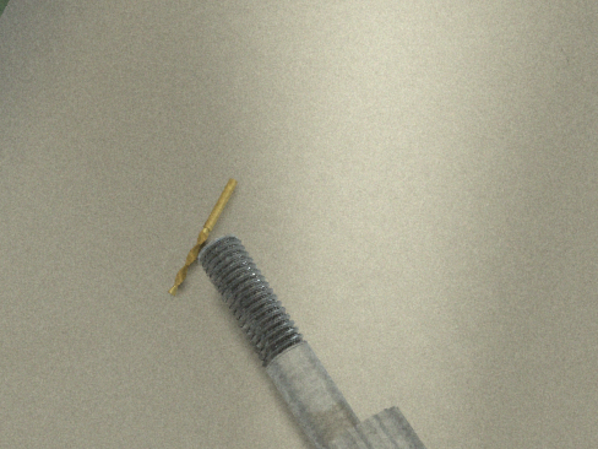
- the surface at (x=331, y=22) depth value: 12 inches
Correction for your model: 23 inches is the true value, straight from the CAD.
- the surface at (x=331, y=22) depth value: 23 inches
